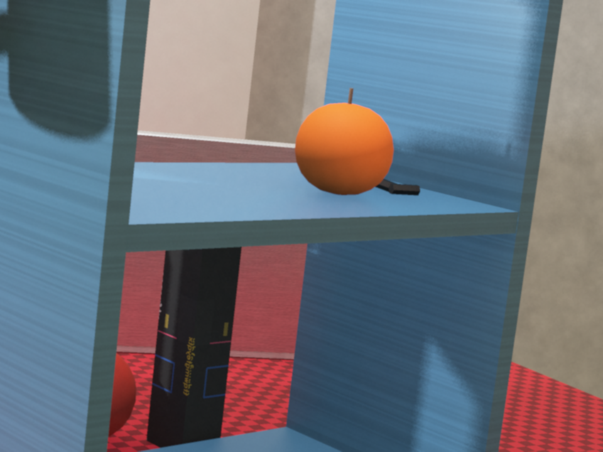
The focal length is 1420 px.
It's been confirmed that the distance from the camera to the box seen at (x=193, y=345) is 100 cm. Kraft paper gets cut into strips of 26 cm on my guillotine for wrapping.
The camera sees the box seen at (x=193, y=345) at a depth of 100 cm.
